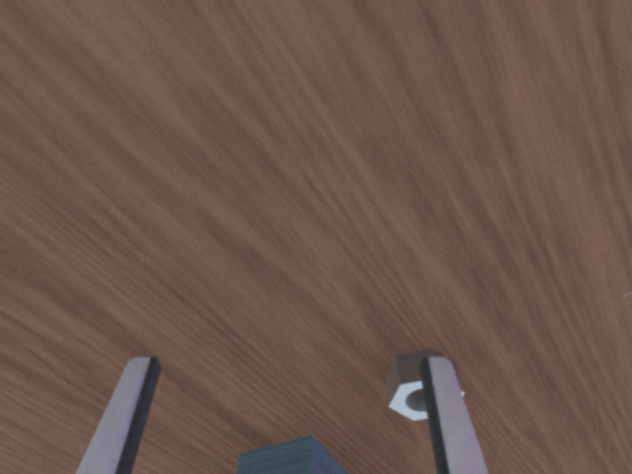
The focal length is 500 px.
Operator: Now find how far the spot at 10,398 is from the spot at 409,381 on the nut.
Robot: 0.128 metres
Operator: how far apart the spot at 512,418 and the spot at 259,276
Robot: 0.104 metres
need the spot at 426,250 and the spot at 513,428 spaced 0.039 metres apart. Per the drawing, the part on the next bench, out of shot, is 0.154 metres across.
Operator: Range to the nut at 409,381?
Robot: 0.14 metres
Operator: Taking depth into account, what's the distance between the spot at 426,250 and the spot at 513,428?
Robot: 0.091 metres
